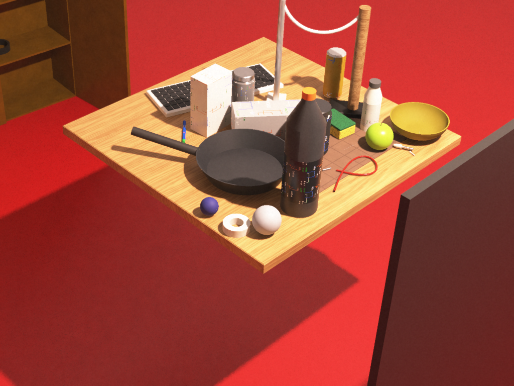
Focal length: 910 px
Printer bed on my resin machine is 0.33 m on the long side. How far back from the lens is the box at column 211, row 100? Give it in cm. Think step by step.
Physical size ≈ 10.7 cm
Edges: (190, 100), (231, 100)
Size in pixels = 231 - 190 = 41 px
Depth = focal length · physical size / size in pixels = 910 · 10.7 / 41 = 237.5 cm
